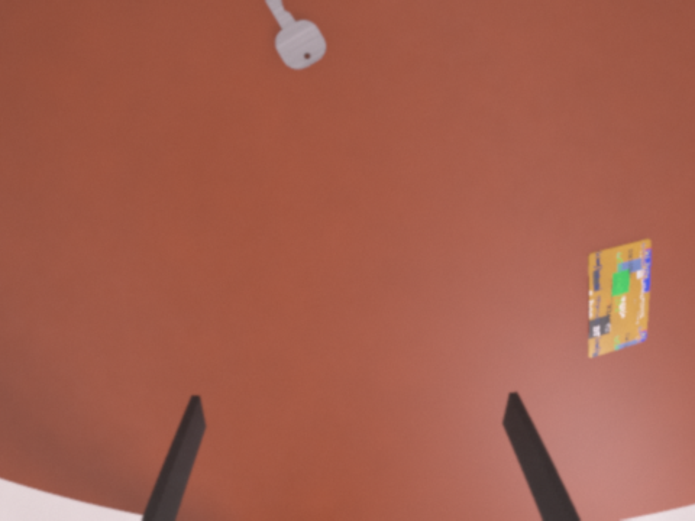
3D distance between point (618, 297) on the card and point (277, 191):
25 cm
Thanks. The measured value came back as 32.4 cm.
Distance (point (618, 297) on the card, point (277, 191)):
32.4 cm
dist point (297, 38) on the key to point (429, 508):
49.3 cm
